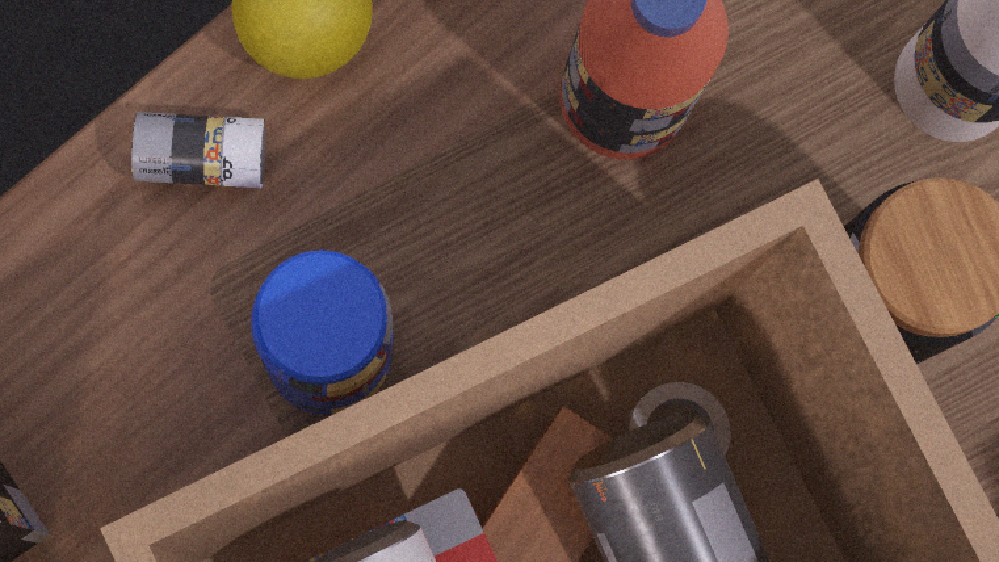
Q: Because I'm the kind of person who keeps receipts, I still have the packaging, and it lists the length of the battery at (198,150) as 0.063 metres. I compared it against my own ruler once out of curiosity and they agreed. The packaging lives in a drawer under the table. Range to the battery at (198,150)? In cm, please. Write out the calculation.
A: Real size ≈ 6.3 cm (given)
Opposite edges: (131, 146), (264, 153)
Apparent size = sqrt((264 - 131)^2 + (153 - 146)^2) = 133 px
Focal length ≈ 2120 px
Depth = focal length * real size / apparent size = 2120 * 6.3 / 133 = 100.4 cm
